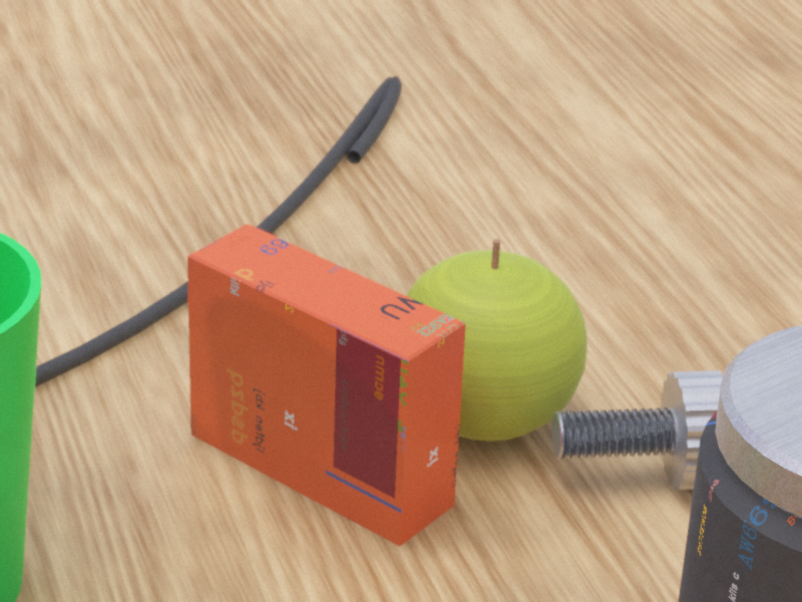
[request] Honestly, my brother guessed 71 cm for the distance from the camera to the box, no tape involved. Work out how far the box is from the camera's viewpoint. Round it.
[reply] 65 cm
